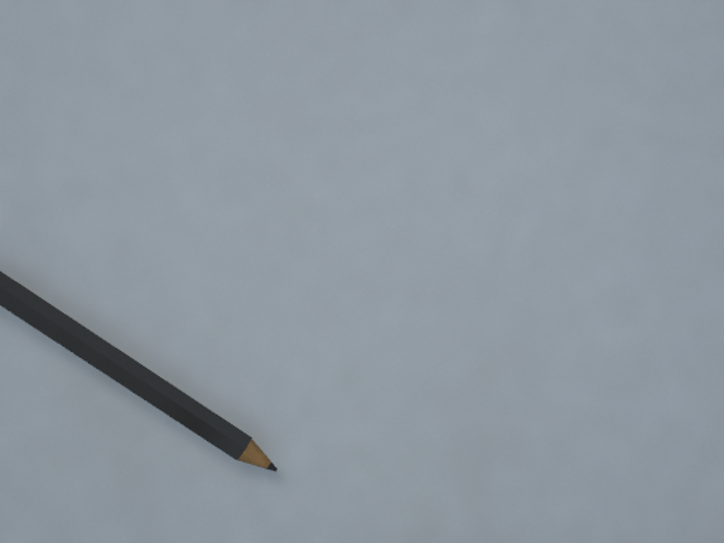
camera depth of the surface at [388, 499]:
16.1 centimeters
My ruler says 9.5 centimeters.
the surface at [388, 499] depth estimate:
9.5 centimeters
